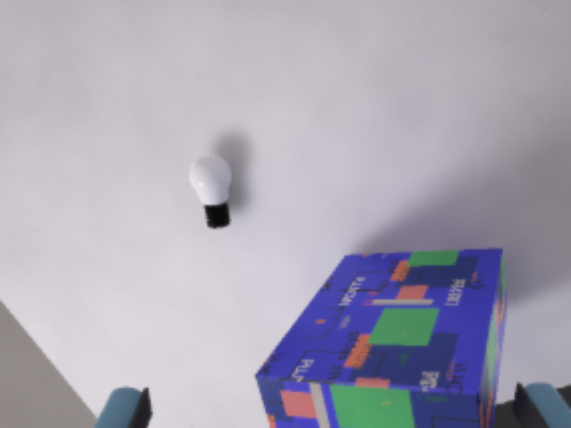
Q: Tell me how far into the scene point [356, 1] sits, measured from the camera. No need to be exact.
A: 21 cm.
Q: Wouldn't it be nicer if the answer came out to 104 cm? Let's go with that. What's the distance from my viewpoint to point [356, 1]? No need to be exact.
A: 21 cm.
